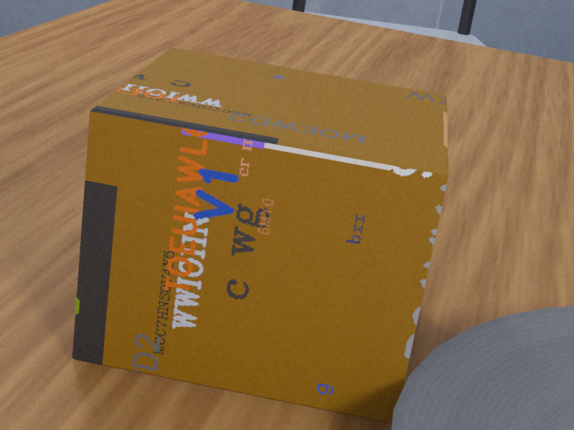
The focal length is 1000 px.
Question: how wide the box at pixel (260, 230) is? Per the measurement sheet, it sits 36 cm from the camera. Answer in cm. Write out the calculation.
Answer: Distance ≈ 36.0 cm (from the question)
Opposite edges: (84, 192), (430, 261)
Span in pixels = √((430 − 84)² + (261 − 192)²) = 353 px
True span = distance × span in pixels ÷ focal length = 36.0 × 353 ÷ 1000 = 12.7 cm
